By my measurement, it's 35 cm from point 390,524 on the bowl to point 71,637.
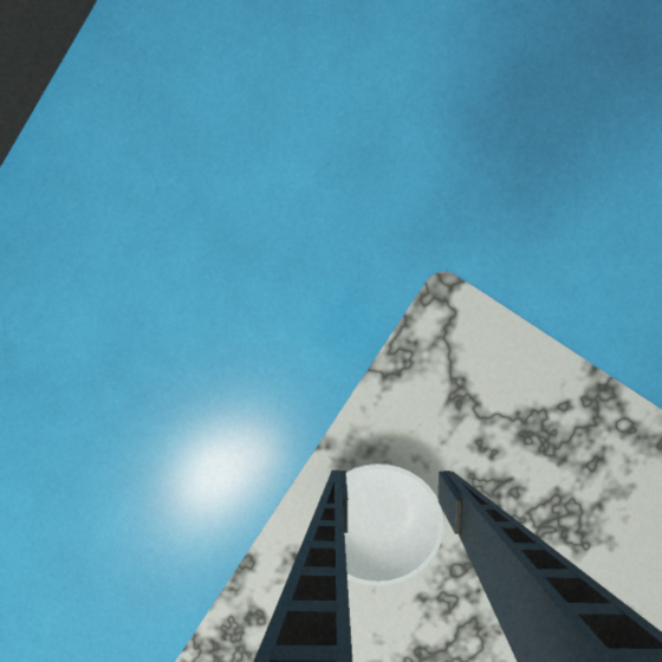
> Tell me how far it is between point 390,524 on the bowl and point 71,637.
From point 390,524 on the bowl to point 71,637 it is 35 cm.
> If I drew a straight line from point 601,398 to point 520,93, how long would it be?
Point 601,398 and point 520,93 are 28 cm apart.
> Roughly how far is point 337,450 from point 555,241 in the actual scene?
Taking depth into account, point 337,450 and point 555,241 are 27.3 cm apart.
